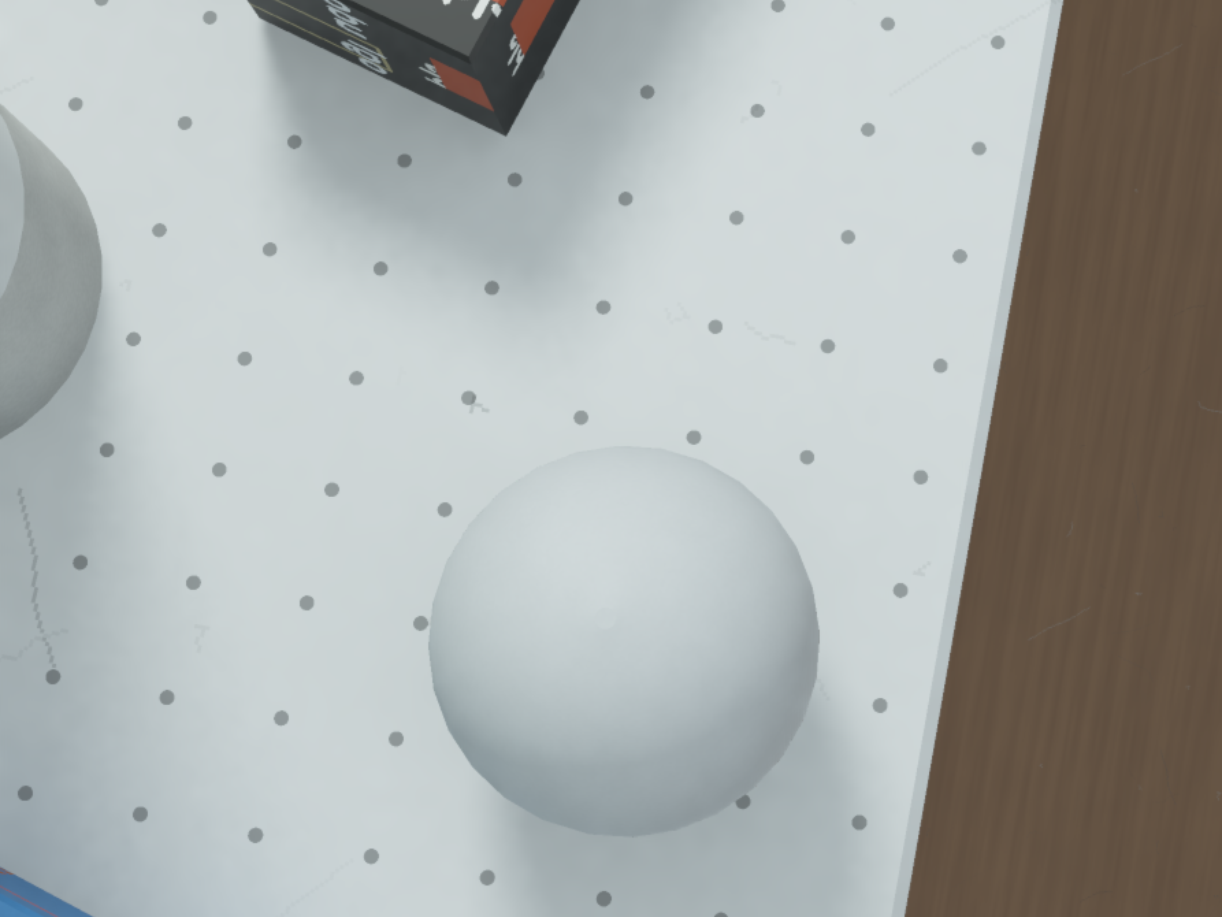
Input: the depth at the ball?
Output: ~36 centimeters
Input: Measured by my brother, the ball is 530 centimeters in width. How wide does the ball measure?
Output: About 5 centimeters, going by the photo. Is 530 centimeters a typo?
